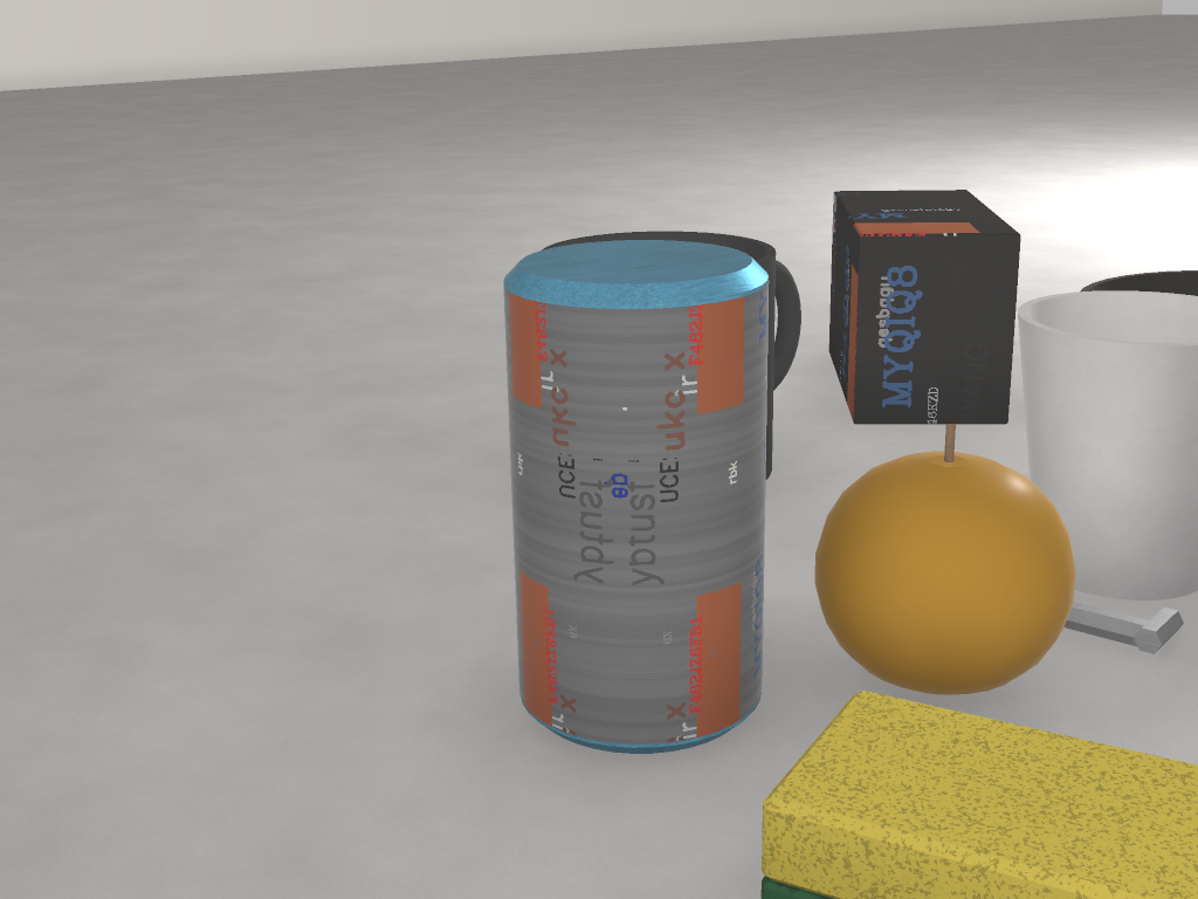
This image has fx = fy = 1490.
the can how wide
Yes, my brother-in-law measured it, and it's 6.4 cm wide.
6.4 cm

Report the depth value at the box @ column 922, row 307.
Around 63.2 cm

